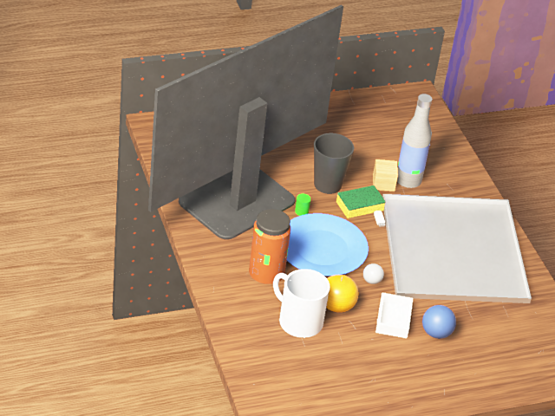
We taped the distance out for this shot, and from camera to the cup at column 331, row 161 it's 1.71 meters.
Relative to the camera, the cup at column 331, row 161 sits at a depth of 1.71 meters.
